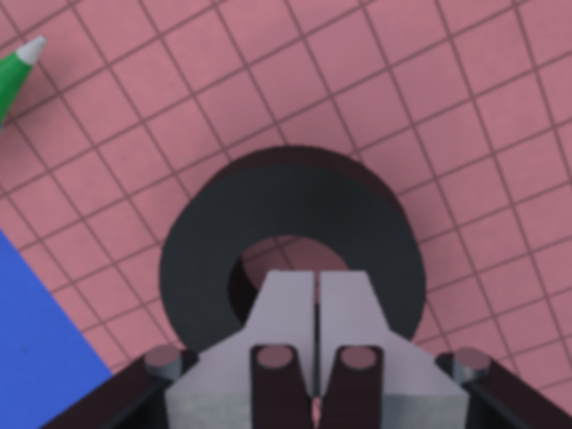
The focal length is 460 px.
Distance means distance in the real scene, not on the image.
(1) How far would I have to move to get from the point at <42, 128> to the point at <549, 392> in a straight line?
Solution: 17 centimeters
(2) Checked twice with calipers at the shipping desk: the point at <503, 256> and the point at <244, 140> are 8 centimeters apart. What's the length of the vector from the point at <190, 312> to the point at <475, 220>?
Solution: 8 centimeters
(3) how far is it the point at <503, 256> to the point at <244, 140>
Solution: 8 centimeters
